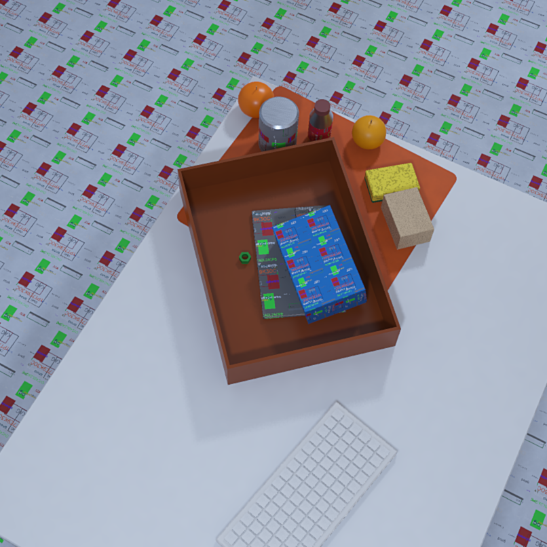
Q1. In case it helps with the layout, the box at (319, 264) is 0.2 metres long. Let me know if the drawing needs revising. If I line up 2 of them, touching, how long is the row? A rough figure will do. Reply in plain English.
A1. Going by the figure you gave, it's 0.4 metres.

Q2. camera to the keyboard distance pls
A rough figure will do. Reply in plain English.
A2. It's 1.8 metres away.

